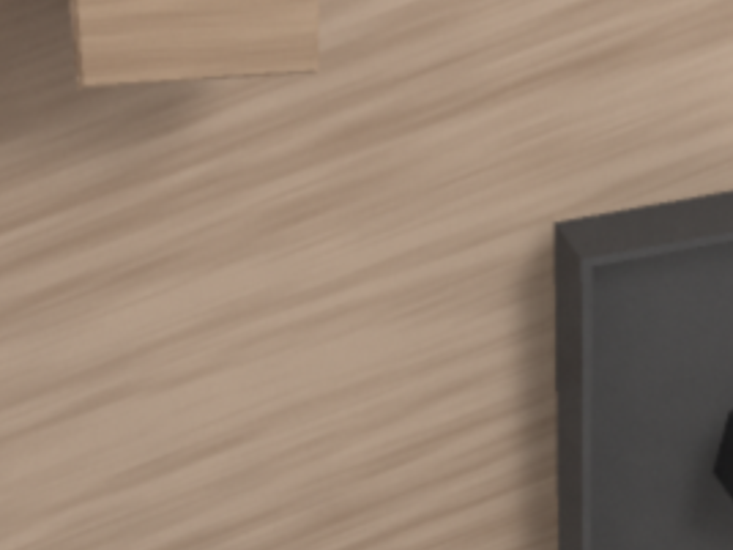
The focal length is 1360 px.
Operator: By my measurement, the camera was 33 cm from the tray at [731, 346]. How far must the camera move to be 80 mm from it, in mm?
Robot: That would be 250 mm.
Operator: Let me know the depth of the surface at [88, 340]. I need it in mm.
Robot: The depth is 293 mm.
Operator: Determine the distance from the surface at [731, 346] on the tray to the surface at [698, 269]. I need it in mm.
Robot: I get 25 mm.
